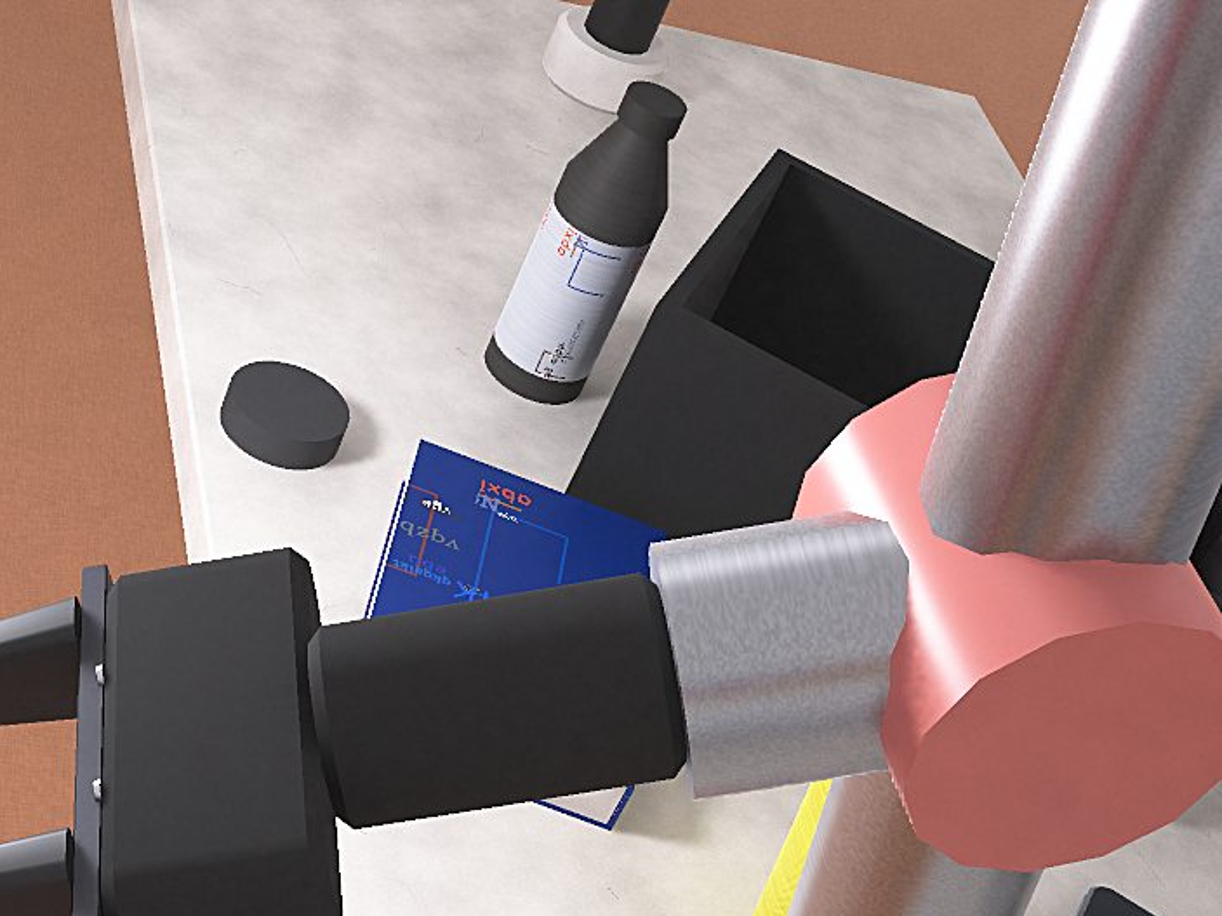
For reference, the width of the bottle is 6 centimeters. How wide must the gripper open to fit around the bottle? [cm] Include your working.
Physical size = 6.0 cm (from the question)
Answer: 6.0 cm
